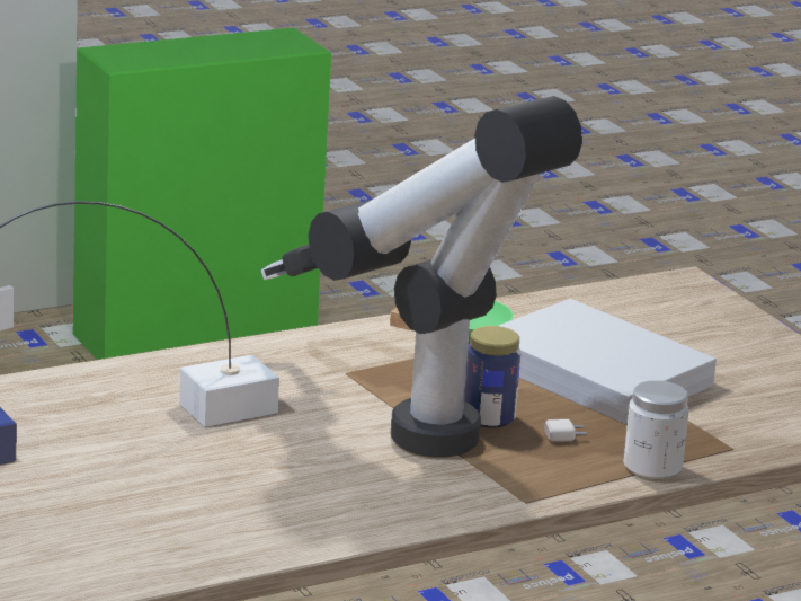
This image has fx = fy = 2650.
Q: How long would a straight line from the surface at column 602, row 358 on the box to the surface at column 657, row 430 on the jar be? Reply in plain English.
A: The vector from the surface at column 602, row 358 on the box to the surface at column 657, row 430 on the jar has a length of 0.27 metres.
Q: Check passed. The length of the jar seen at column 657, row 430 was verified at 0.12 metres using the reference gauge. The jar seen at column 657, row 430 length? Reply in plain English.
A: The overall length of the jar seen at column 657, row 430 works out to 0.12 metres.
